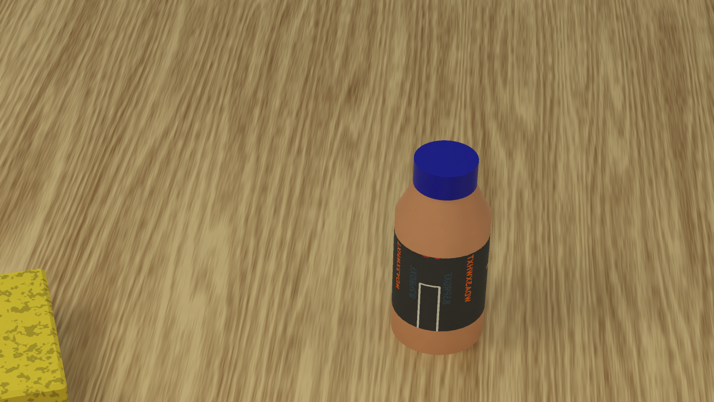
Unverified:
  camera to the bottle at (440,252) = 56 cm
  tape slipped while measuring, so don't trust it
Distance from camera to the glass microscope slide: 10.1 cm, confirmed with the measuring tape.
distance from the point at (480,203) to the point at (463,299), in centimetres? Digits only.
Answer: 4.9
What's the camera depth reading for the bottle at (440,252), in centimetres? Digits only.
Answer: 75.5
